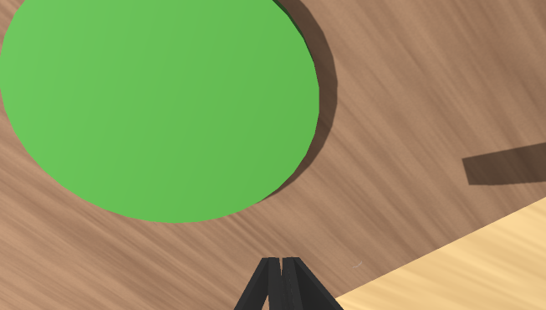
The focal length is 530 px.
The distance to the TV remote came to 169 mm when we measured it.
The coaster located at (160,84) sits 146 mm from the camera.
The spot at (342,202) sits 181 mm from the camera.
